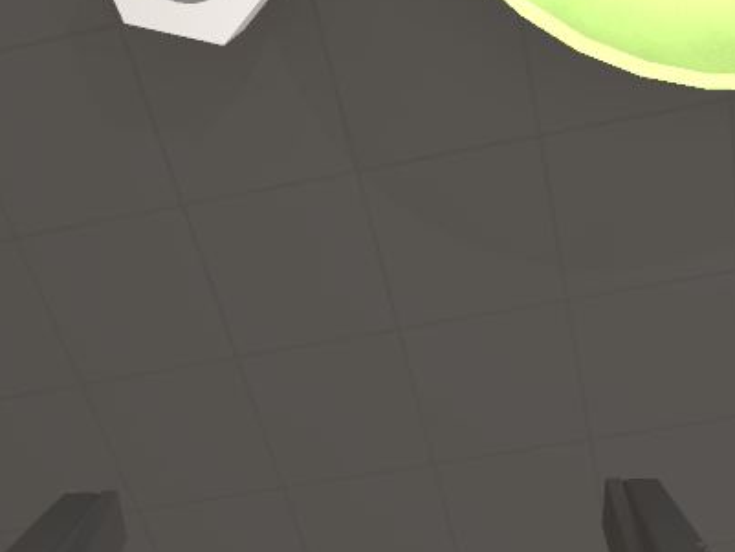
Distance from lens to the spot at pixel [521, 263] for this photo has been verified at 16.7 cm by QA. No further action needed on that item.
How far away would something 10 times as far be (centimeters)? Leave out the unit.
167
